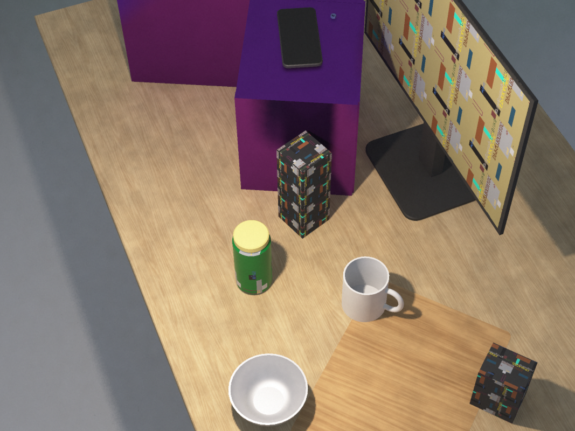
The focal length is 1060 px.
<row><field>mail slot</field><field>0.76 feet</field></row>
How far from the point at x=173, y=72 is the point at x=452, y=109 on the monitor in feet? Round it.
2 feet
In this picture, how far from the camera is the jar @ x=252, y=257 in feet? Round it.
6 feet
